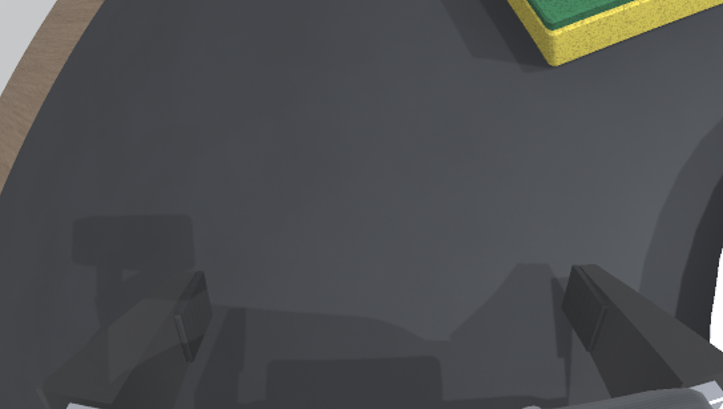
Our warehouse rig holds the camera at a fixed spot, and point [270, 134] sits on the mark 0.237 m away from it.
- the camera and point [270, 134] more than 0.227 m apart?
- Yes
